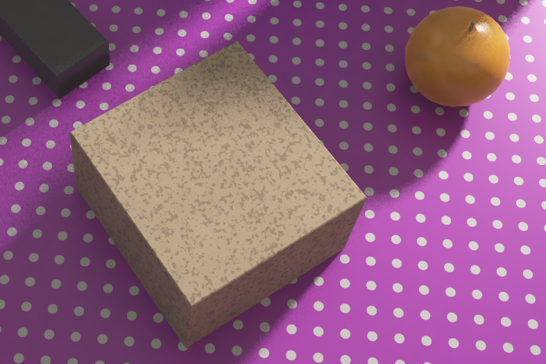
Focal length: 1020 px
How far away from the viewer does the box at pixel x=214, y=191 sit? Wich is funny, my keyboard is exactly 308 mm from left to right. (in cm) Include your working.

Physical size: about 15.5 cm
Opposite edges: (118, 249), (305, 123)
Size in the image = sqrt((305 - 118)^2 + (249 - 123)^2) = 225 px
Depth = focal length * physical size / size in the image = 1020 * 15.5 / 225 = 70.3 cm
